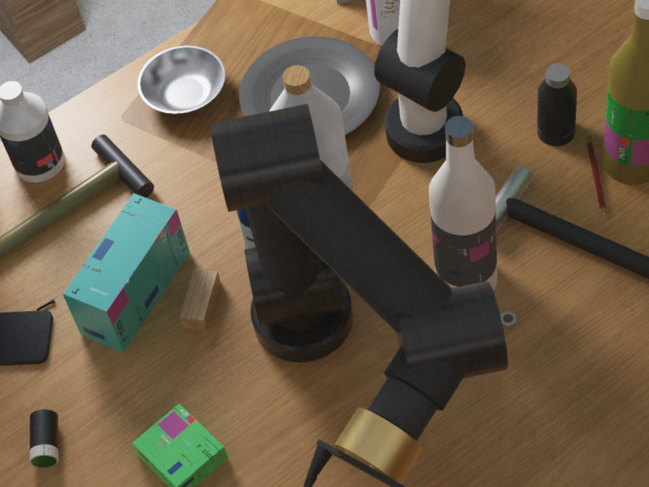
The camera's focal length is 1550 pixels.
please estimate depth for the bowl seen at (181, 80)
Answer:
about 215 centimeters
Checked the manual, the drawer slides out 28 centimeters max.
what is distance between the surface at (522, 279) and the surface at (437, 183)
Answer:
about 23 centimeters
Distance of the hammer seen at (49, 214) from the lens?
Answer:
about 201 centimeters
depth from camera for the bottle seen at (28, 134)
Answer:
about 200 centimeters
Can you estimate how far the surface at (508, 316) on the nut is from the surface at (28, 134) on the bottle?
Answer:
about 66 centimeters
